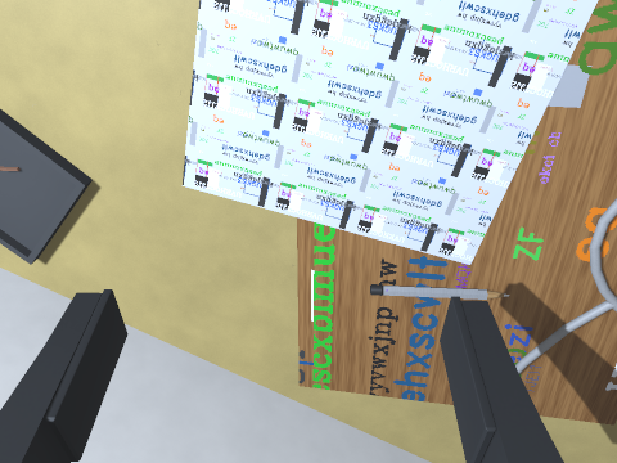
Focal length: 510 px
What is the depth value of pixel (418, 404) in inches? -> 17 inches
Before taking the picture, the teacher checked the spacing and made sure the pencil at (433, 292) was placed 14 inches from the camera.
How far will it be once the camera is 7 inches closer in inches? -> 7 inches
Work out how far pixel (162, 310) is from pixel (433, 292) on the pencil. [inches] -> 8.5 inches
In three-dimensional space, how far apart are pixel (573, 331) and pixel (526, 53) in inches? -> 7.9 inches
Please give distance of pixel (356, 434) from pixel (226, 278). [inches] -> 15.7 inches
